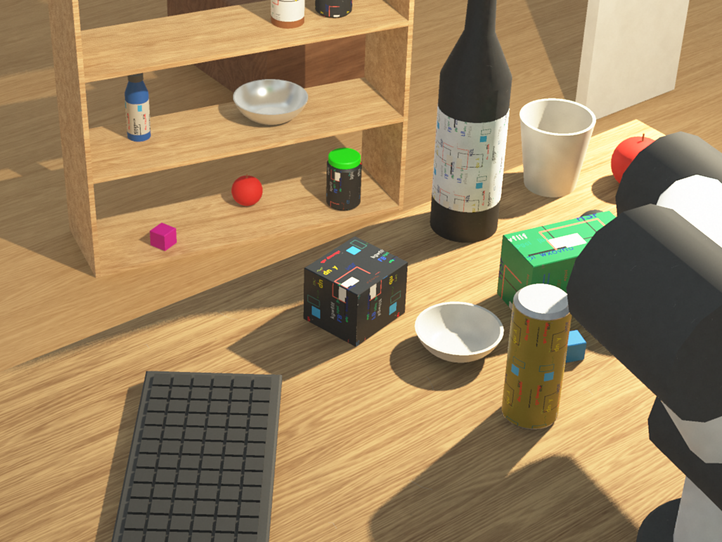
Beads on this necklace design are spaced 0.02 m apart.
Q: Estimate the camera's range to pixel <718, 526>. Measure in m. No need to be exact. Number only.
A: 1.16
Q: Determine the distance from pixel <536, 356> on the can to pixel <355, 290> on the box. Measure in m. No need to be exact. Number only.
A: 0.21
